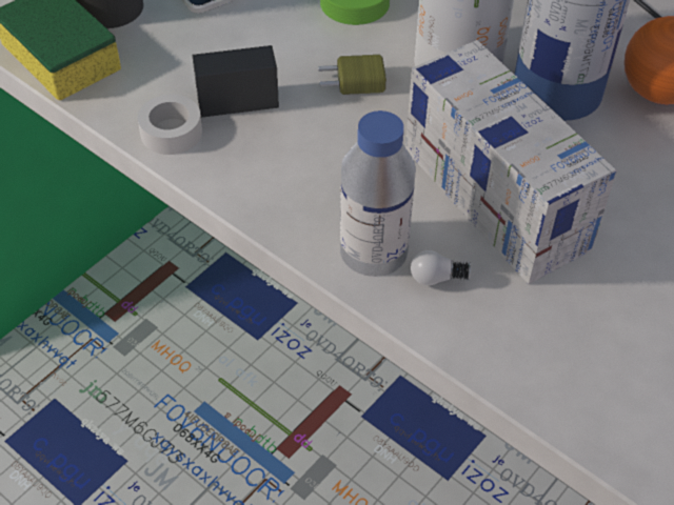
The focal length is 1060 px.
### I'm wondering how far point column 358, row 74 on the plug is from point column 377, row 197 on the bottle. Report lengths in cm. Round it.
Around 21 centimeters

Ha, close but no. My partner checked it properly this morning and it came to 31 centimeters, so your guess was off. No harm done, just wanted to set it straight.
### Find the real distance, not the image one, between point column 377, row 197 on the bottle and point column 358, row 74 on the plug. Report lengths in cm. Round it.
31 centimeters

